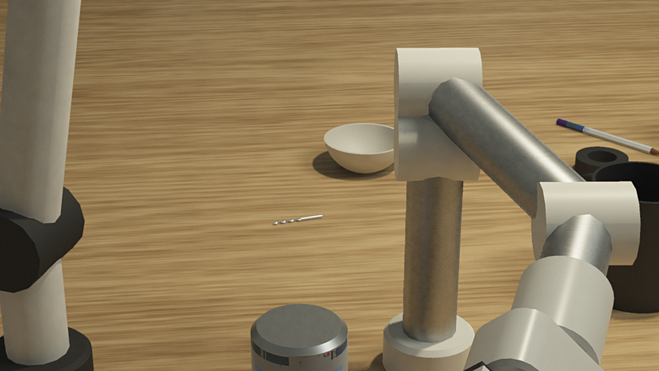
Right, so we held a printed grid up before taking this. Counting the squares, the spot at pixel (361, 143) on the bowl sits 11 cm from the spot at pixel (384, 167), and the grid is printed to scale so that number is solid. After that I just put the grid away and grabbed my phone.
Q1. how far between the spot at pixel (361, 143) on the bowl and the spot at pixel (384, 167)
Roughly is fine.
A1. 11 cm

